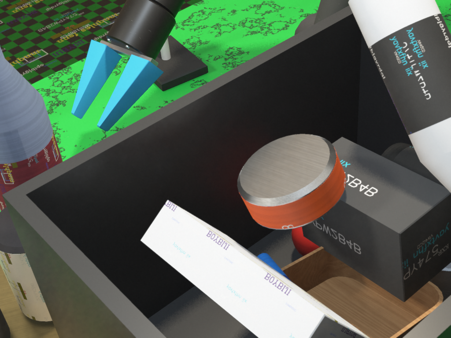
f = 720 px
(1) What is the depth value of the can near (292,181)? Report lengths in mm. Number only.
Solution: 558
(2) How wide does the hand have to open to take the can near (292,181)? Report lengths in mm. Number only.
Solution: 82
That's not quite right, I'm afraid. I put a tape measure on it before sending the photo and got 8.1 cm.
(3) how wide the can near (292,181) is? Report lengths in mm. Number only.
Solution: 81
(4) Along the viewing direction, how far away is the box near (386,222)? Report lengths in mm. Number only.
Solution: 548
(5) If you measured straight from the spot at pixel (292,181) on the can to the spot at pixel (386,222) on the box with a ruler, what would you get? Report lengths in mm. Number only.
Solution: 78
